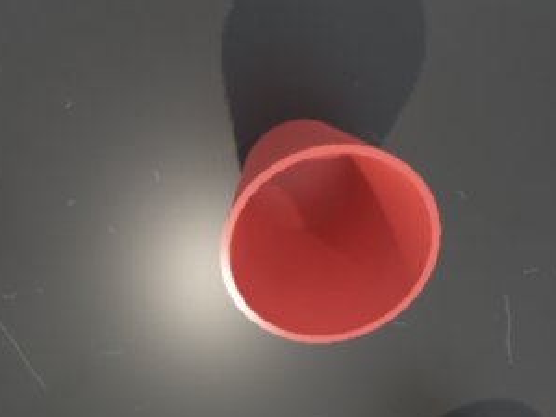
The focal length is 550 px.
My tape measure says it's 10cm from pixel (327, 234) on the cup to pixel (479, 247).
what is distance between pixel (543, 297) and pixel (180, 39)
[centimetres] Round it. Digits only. 27
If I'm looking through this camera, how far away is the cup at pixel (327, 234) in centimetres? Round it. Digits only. 31
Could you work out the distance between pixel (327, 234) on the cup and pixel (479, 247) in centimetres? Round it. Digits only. 10
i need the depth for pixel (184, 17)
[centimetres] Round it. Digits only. 28
